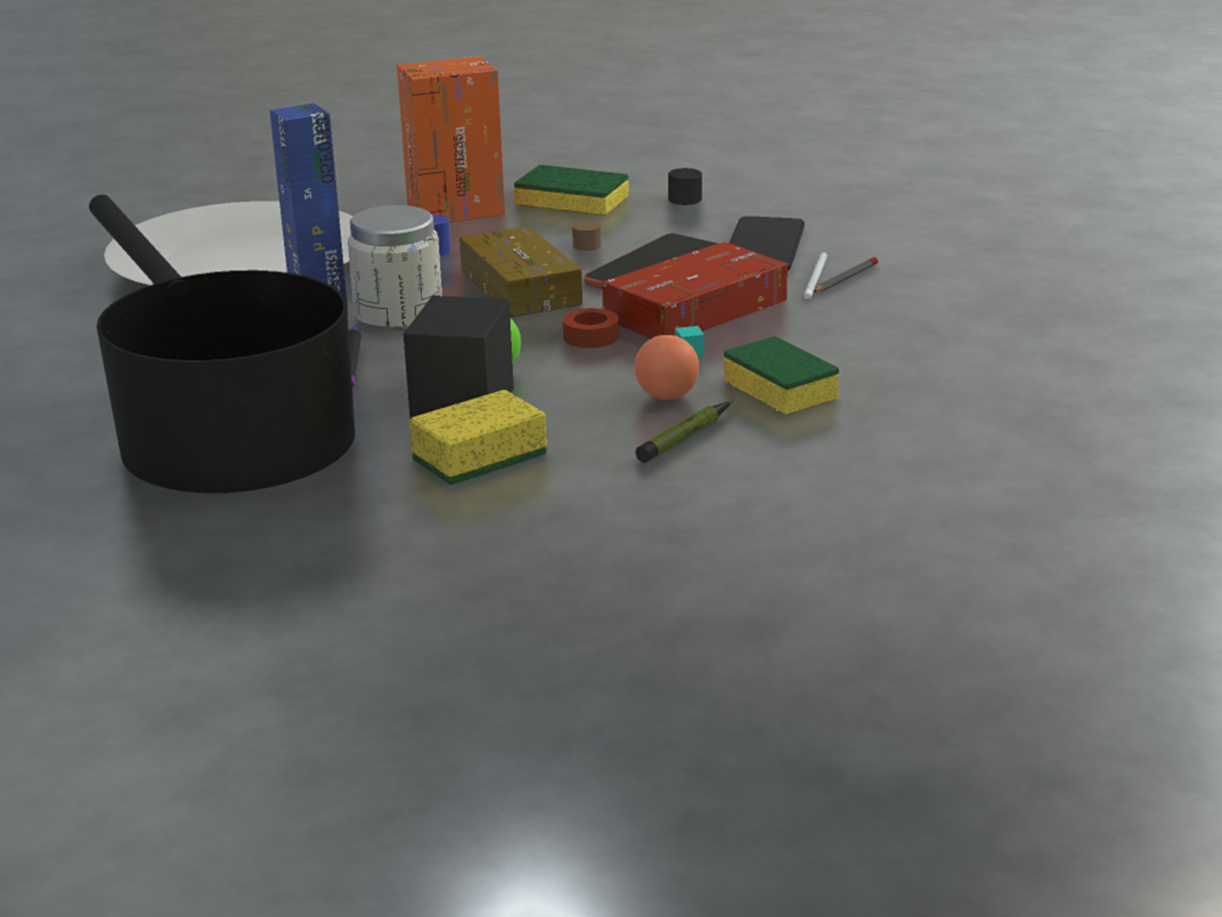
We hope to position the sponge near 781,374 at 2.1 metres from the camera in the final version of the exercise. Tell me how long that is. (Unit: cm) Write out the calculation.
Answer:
Depth ≈ 168.8 cm
Opposite edges: (728, 349), (830, 400)
Size in the image = √((830 - 728)² + (400 - 349)²) = 114 px
Focal length ≈ 1920 px
Physical size = depth · size in the image / focal length = 168.8 · 114 / 1920 = 10.0 cm
